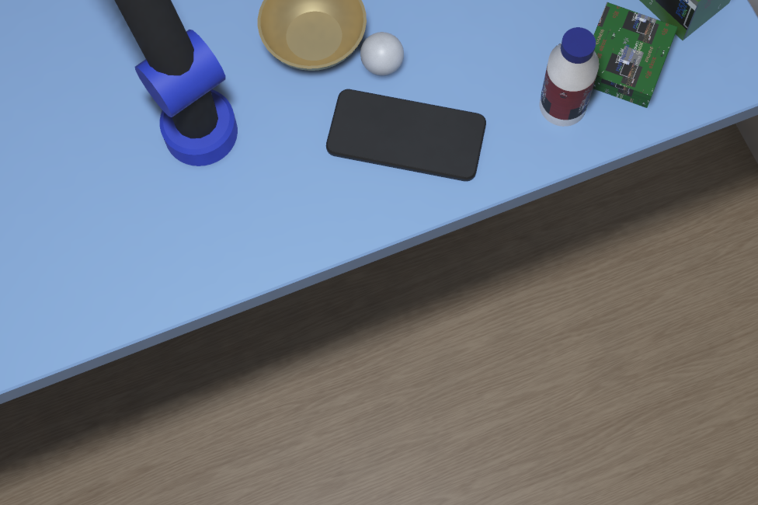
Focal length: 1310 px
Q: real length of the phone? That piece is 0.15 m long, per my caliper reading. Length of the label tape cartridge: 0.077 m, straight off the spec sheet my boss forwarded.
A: 0.15 m.
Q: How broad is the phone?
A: 0.07 m.
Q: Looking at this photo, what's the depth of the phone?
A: 1.29 m.
